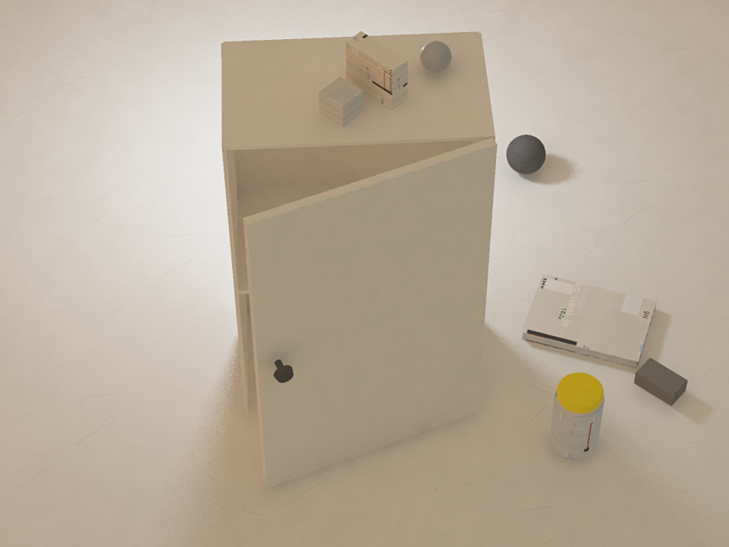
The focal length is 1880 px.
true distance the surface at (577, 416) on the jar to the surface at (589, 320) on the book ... 0.3 metres.
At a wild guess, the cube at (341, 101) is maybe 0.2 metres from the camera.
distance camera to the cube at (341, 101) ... 2.4 metres.
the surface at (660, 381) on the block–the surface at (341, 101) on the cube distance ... 0.8 metres.
